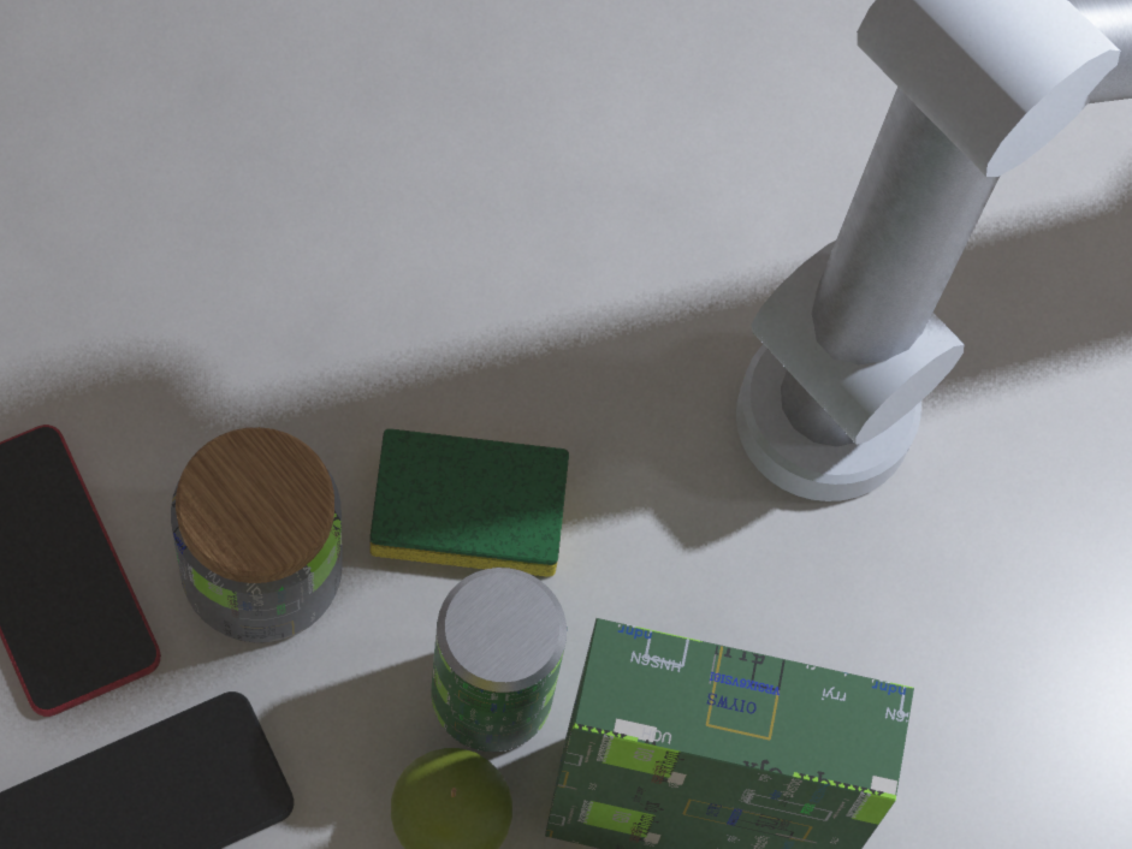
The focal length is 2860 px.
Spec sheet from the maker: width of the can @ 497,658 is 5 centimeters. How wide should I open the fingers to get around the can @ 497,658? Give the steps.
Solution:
Physical span ≈ 5.0 cm (from the question)
There's nothing to calculate: the width is 5.0 cm.
